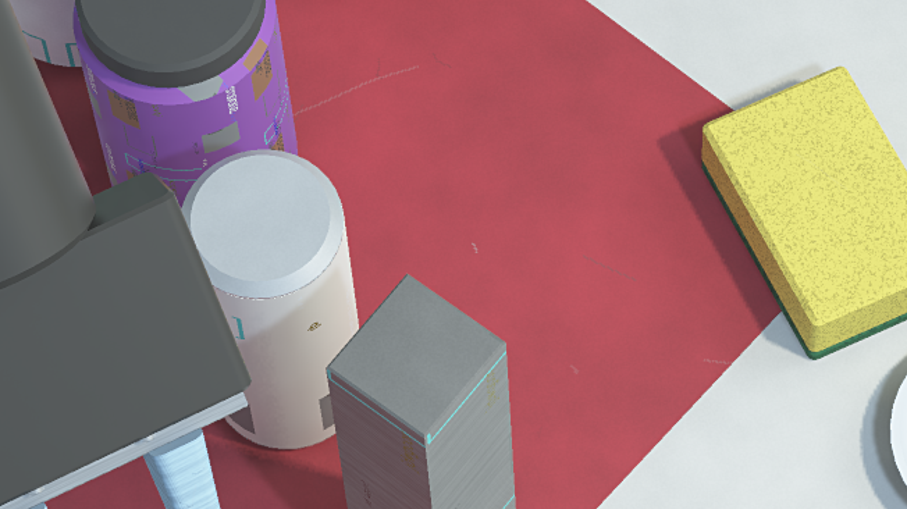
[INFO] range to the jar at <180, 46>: 4.4 feet.
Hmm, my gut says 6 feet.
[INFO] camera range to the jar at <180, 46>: 4.4 feet.
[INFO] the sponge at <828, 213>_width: 0.2 feet.
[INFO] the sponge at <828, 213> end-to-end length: 0.3 feet.
